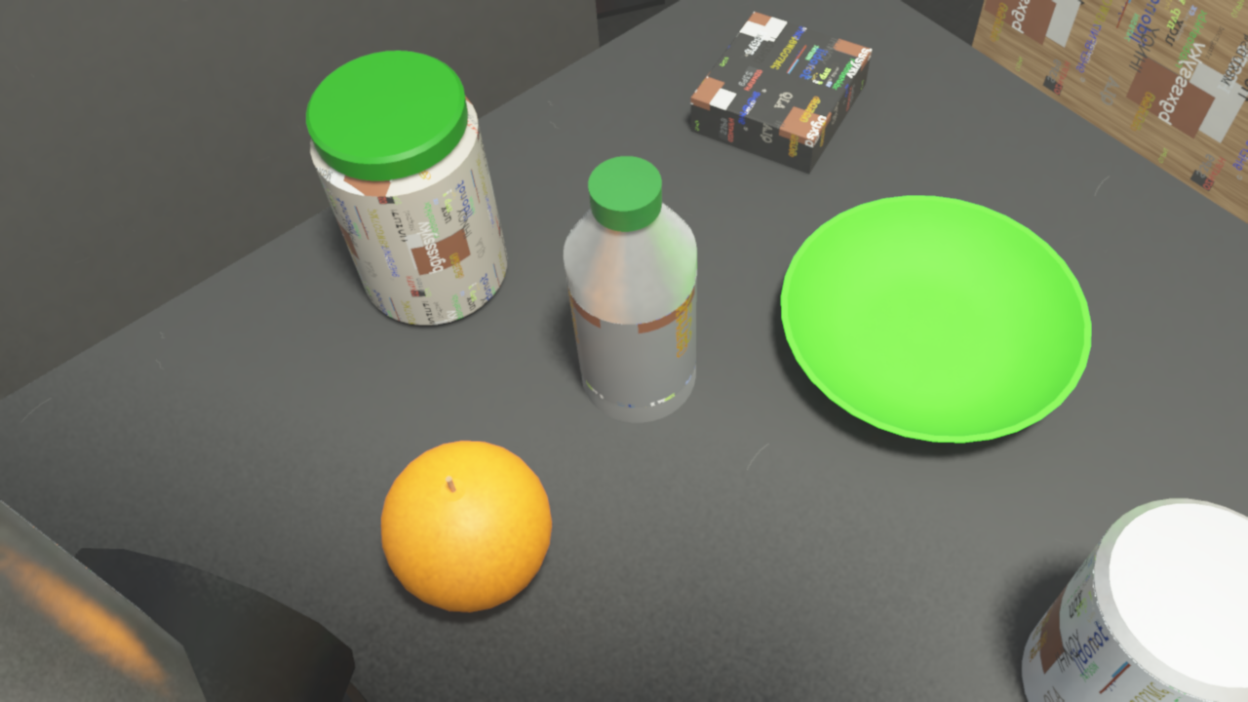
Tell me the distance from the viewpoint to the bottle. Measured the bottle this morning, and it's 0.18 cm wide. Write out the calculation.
0.18 cm can't be right, so I'll go by the picture.
Physical size: about 5.6 cm
Opposite edges: (568, 289), (695, 289)
Apparent size = 695 - 568 = 127 px
Focal length: about 1100 px
Depth = focal length * physical size / apparent size = 1100 * 5.6 / 127 = 48.5 cm
